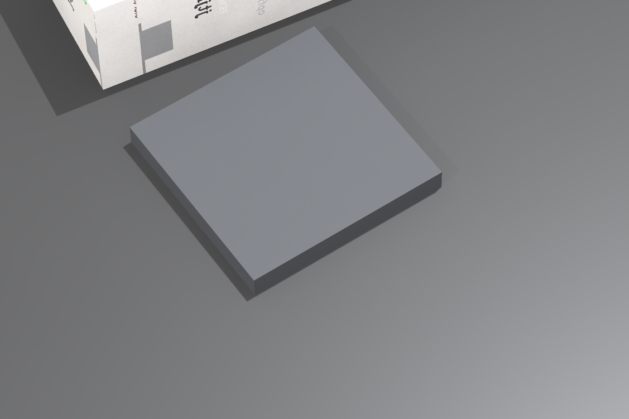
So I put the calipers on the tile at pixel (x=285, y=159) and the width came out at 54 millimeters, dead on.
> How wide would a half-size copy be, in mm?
27
